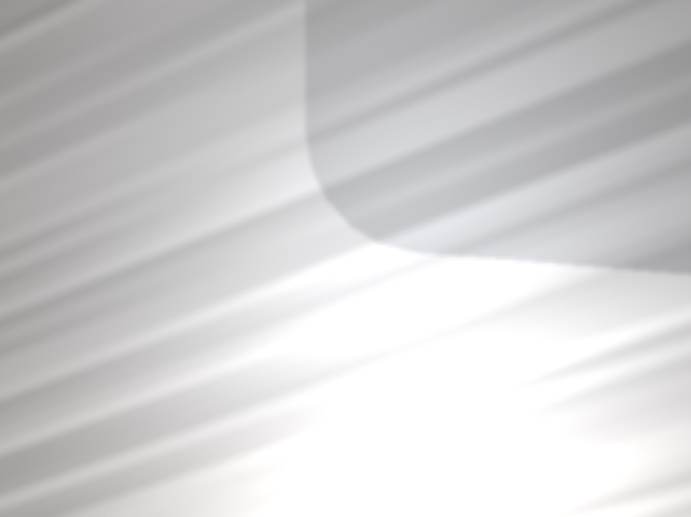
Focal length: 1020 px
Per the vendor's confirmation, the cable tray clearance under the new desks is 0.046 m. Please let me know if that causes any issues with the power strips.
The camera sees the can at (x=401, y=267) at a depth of 0.039 m.
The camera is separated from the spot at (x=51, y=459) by 0.042 m.
